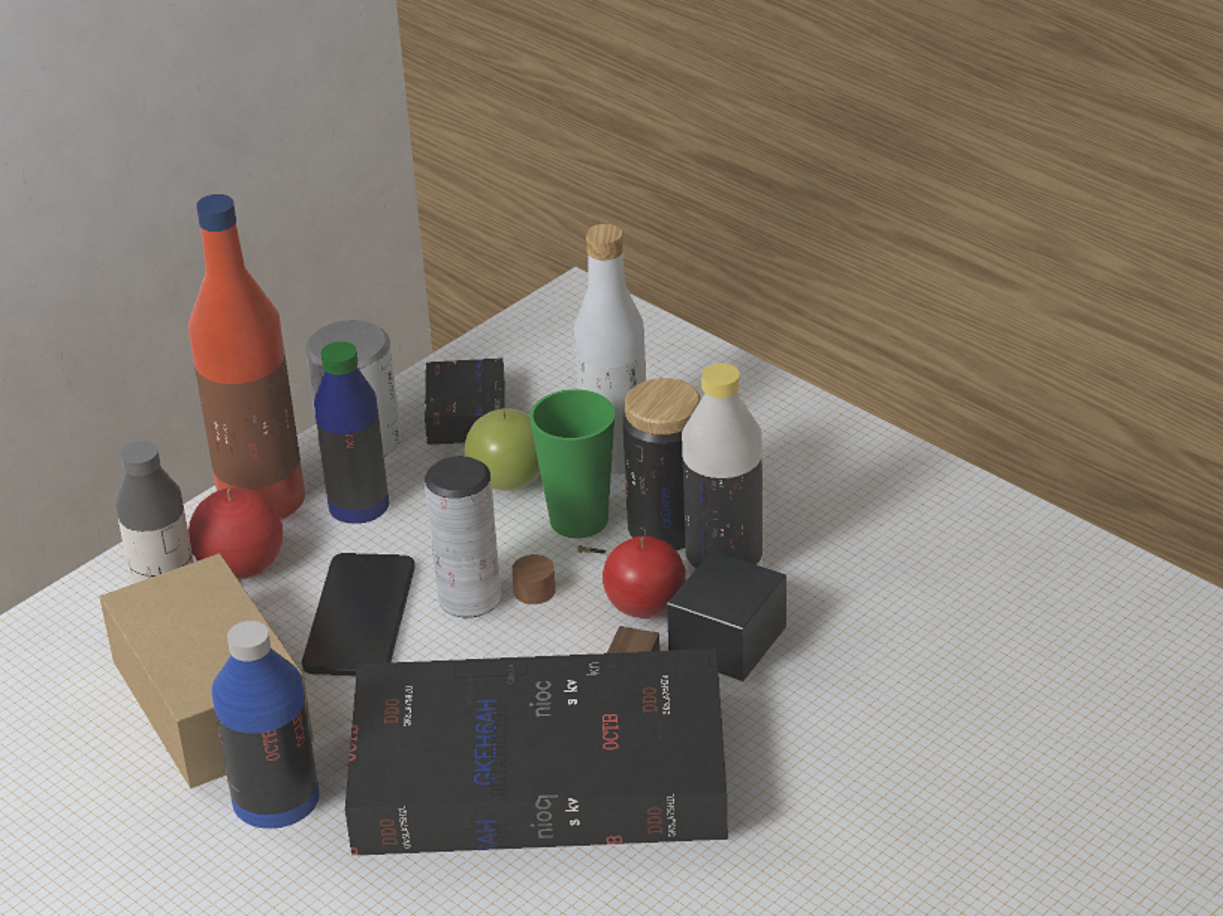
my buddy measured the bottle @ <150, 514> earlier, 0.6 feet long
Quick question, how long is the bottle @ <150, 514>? 0.6 feet
